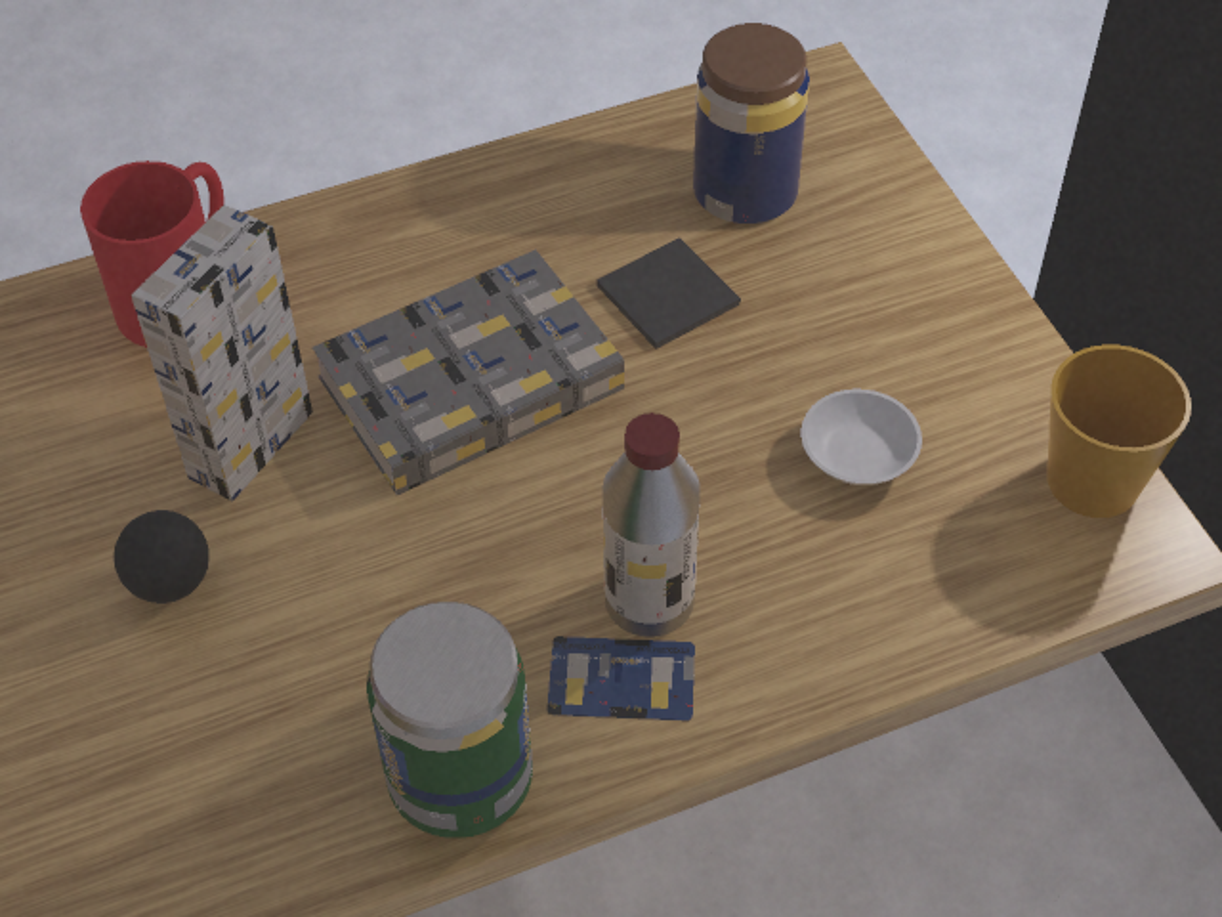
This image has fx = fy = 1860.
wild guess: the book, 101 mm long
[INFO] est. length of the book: 174 mm
